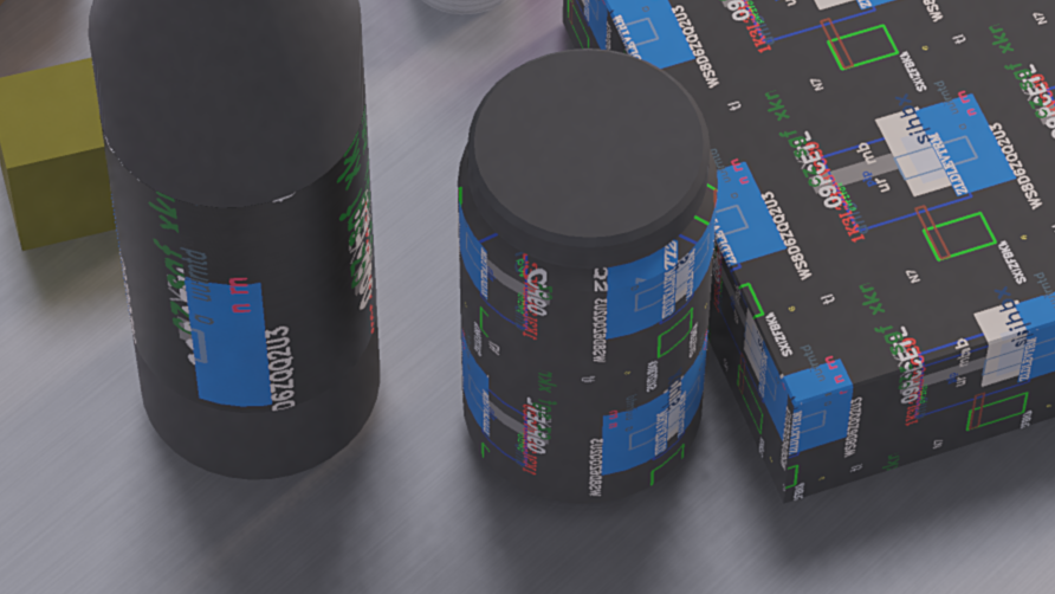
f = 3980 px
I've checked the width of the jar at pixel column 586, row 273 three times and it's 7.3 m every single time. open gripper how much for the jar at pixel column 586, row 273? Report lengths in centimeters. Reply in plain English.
It looks closer to 7.3cm, so I'd double-check that 7.3 m.
